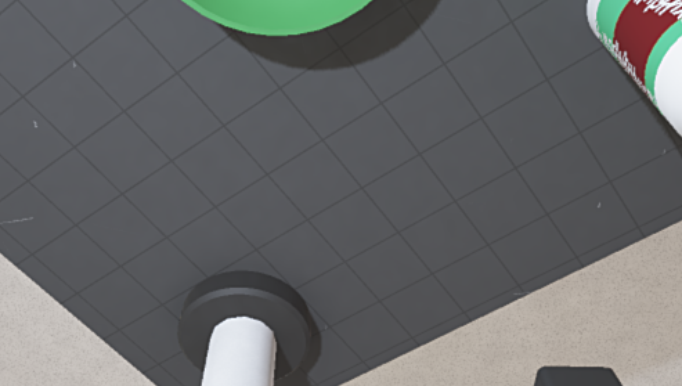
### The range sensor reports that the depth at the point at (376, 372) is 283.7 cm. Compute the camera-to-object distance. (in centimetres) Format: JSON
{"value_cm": 283.7}

